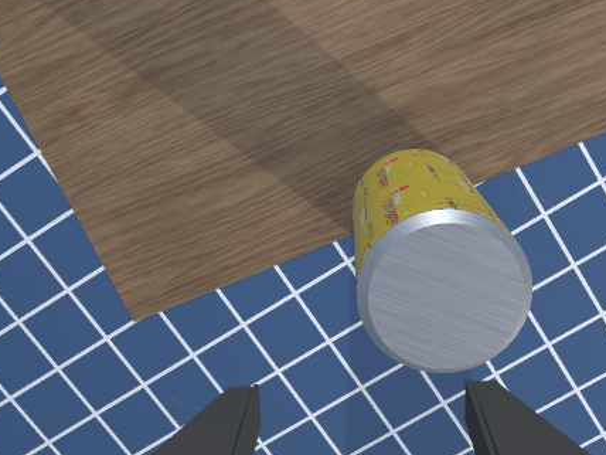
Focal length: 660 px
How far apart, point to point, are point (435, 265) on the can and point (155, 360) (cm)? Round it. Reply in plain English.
From point (435, 265) on the can to point (155, 360) it is 22 centimeters.
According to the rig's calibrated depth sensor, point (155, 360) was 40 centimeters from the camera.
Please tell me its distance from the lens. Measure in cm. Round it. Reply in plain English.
The range from the camera to point (155, 360) is 40 centimeters.
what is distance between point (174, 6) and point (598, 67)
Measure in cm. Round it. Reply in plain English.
From point (174, 6) to point (598, 67) it is 22 centimeters.
